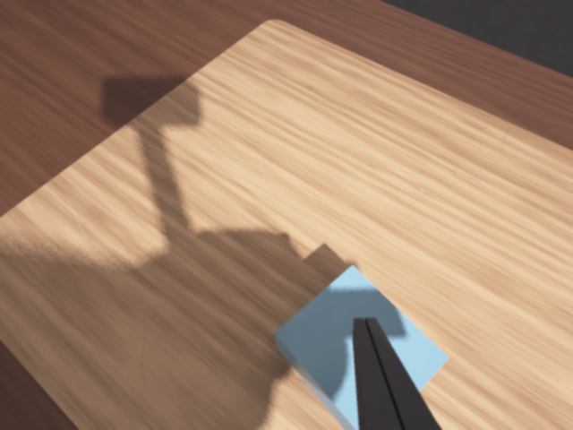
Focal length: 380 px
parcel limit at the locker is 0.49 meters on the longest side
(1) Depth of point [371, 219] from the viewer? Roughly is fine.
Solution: ~0.22 meters.
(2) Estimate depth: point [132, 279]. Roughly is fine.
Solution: ~0.21 meters.
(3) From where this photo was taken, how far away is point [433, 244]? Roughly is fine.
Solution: ~0.22 meters.
